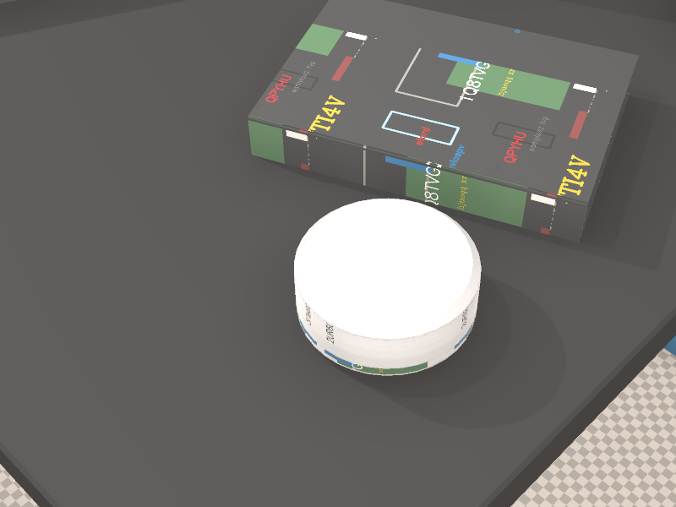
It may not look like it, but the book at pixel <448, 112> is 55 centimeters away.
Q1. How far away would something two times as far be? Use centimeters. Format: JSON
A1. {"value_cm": 110}

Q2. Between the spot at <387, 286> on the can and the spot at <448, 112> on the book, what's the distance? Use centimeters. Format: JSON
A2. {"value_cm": 13}

